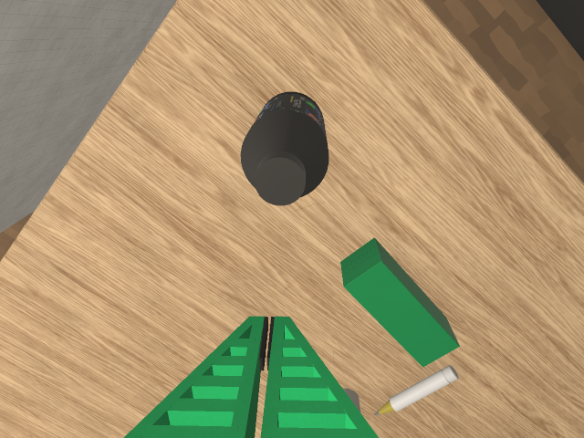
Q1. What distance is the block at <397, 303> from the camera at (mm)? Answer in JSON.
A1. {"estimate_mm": 400}

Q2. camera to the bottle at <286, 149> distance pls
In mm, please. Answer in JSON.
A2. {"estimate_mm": 249}

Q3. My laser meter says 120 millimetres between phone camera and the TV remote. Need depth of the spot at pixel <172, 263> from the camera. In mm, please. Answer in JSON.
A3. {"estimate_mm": 449}

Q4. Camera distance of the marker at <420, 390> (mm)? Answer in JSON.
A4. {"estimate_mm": 493}

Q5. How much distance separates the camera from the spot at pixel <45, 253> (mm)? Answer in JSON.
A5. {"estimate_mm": 450}

